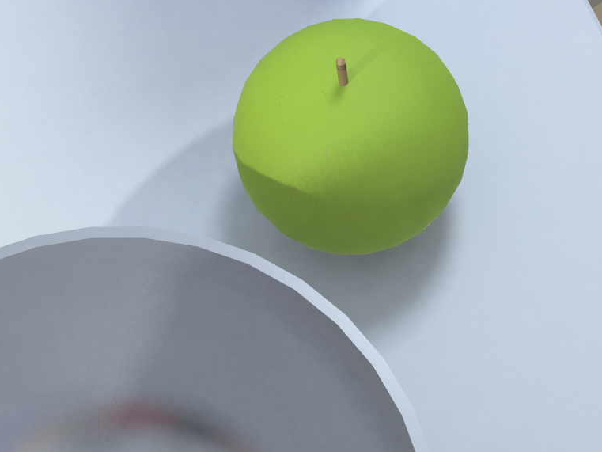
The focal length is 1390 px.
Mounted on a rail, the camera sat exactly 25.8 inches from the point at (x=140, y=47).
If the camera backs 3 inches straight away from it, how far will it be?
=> 28.8 inches
